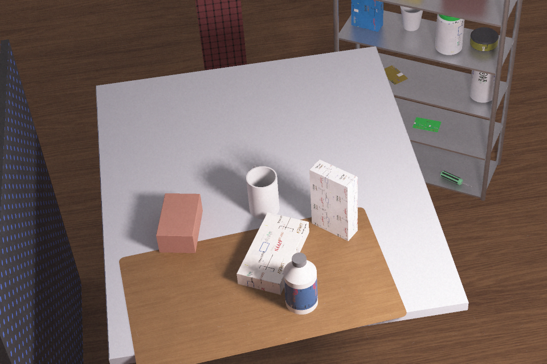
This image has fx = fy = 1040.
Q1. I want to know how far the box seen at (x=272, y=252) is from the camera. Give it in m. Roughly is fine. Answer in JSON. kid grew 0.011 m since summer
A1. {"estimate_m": 2.3}

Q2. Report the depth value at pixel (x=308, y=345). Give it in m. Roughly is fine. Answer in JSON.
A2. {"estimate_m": 3.1}

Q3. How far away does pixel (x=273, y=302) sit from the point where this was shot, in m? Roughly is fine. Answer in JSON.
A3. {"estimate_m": 2.2}

